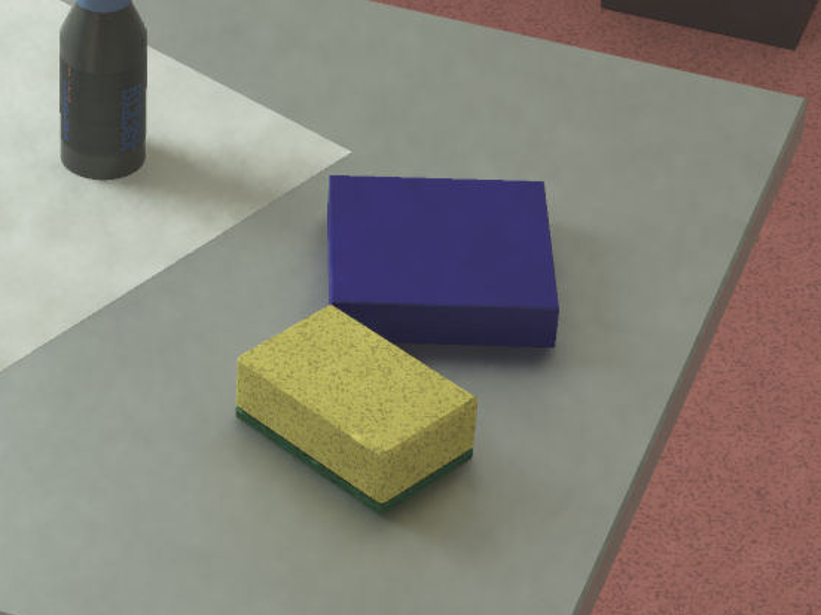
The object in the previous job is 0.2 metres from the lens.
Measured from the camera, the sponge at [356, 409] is 1.45 metres away.
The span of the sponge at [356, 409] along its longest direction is 0.11 metres.
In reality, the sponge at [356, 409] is 0.07 metres wide.
